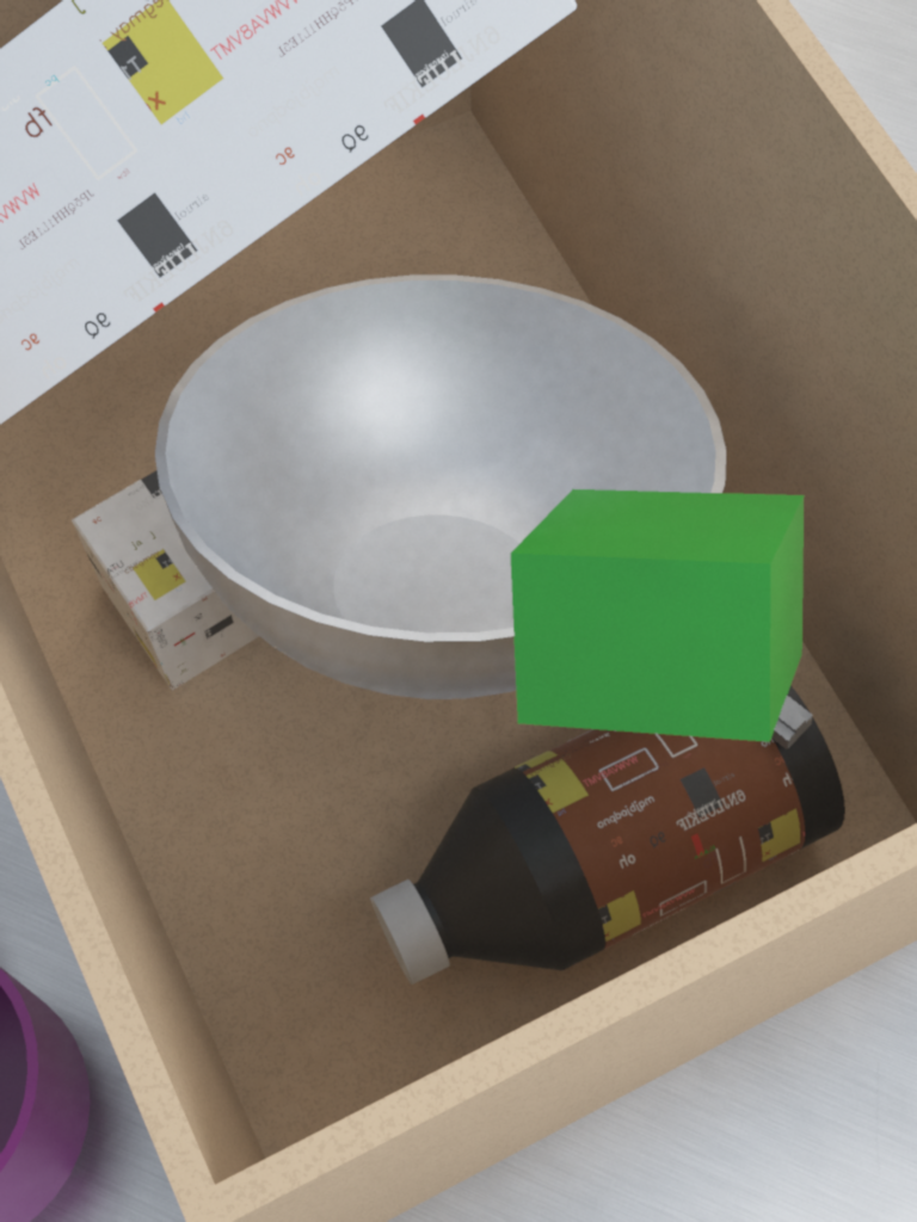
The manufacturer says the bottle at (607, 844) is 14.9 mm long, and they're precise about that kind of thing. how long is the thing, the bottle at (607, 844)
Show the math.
14.9 mm can't be right, so I'll go by the picture.
Distance ≈ 52.3 cm
Edges: (389, 943), (818, 728)
Size in pixels = √((818 - 389)² + (943 - 728)²) = 480 px
Focal length ≈ 1700 px
Actual size = distance × size in pixels / focal length = 52.3 × 480 / 1700 = 14.8 cm
